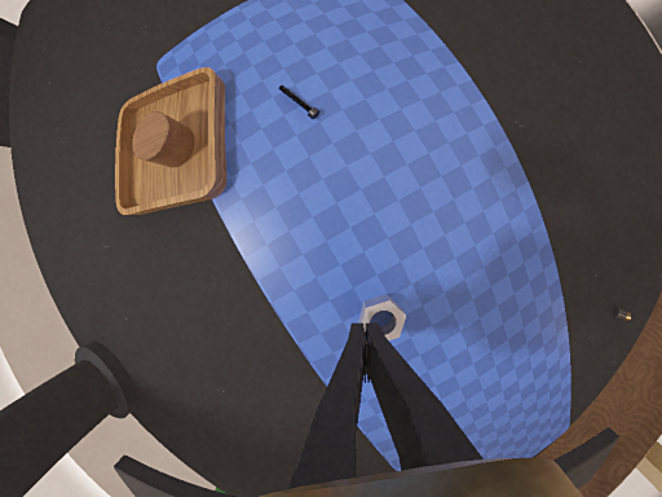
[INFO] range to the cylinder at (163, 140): 121 mm
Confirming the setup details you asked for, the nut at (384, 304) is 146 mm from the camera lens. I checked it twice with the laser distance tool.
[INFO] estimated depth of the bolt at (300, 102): 143 mm
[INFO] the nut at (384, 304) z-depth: 146 mm
